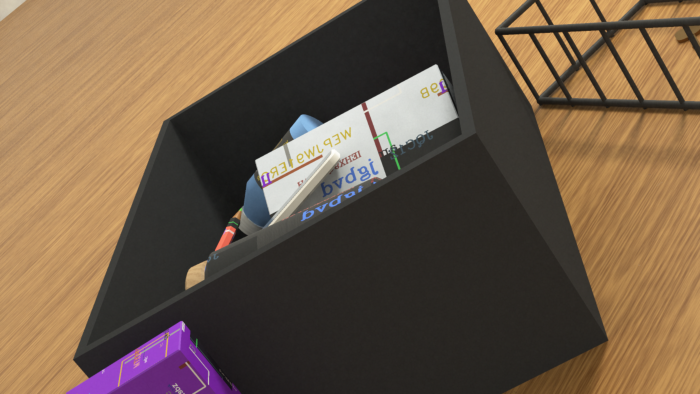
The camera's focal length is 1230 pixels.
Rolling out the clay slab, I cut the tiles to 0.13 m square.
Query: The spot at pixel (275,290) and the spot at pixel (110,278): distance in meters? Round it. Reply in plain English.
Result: Estimated: 0.17 m.
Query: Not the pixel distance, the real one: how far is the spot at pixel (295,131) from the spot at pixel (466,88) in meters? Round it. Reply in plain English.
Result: Looks like 0.32 m.
